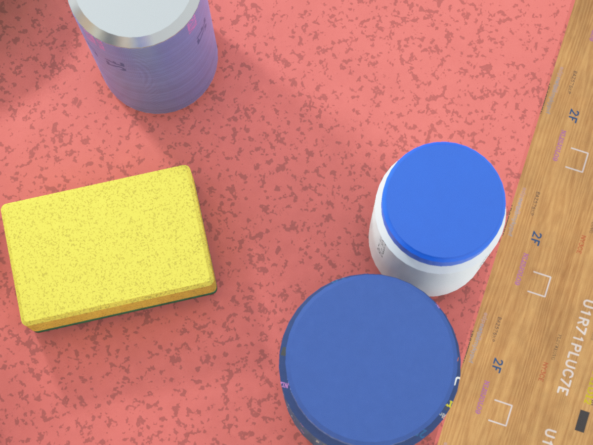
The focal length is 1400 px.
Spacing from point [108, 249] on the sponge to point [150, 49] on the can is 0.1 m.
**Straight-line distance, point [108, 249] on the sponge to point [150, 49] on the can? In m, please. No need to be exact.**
0.1 m

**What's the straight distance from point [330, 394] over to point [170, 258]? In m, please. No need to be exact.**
~0.12 m

